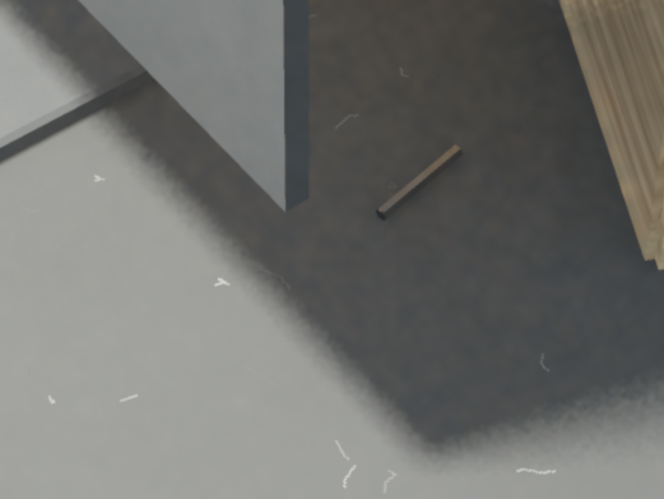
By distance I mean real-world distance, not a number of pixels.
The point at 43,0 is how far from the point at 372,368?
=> 19.3cm
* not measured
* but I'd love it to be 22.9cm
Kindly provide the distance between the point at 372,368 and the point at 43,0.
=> 19.3cm
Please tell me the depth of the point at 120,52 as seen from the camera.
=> 94.9cm
